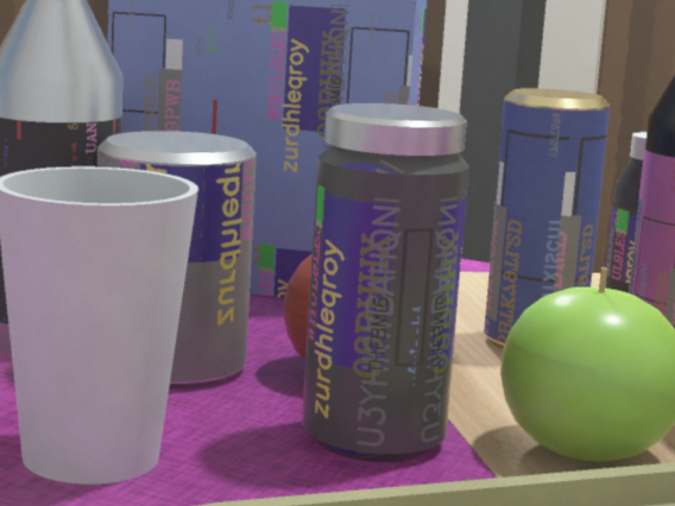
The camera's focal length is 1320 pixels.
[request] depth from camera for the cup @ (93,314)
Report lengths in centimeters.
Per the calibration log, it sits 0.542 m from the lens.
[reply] 54.2 cm
